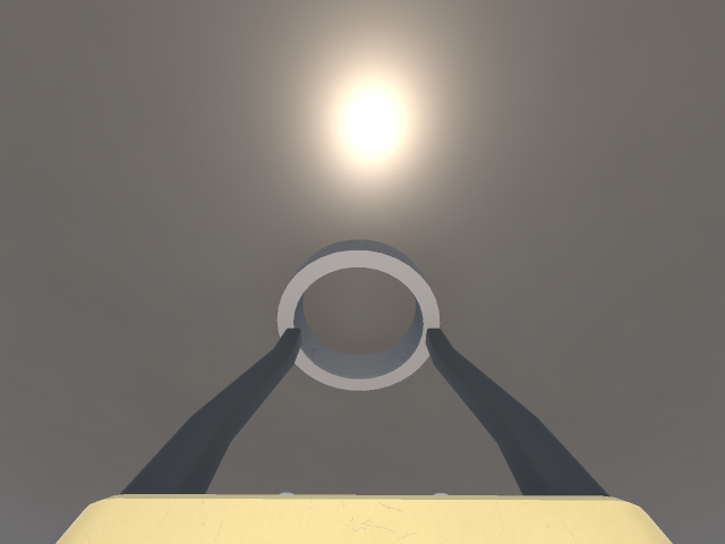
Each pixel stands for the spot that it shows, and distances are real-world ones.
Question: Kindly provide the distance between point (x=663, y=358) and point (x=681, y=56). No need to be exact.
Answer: 19 centimetres

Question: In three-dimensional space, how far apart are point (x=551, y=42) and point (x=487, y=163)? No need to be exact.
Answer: 6 centimetres

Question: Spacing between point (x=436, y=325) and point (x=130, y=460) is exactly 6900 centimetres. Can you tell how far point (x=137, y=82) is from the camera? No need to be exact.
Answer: 13 centimetres

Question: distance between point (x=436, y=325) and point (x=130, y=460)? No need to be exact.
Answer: I think there's been a mix-up: it looks like 30 centimetres, not 6900 centimetres.

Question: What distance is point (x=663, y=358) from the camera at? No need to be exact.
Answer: 19 centimetres

